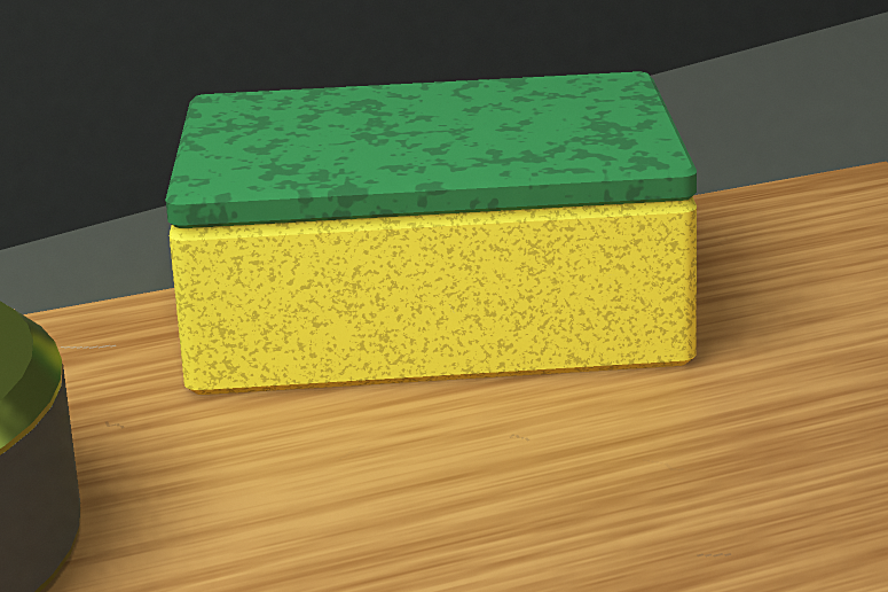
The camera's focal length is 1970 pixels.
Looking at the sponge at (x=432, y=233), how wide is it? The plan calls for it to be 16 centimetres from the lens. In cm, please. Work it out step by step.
Depth ≈ 36.1 cm
Edges: (171, 246), (696, 214)
Size in pixels = √((696 − 171)² + (246 − 214)²) = 526 px
Real size = depth × size in pixels / focal length = 36.1 × 526 / 1970 = 9.6 cm
